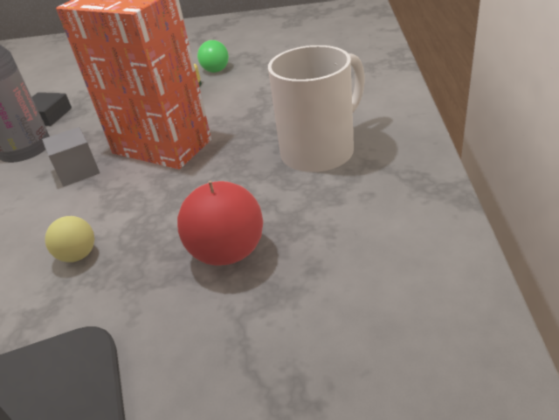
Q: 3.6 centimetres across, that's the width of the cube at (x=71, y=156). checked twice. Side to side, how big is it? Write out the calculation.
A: Actual span = 3.6 cm, as given
Answer: 3.6 cm
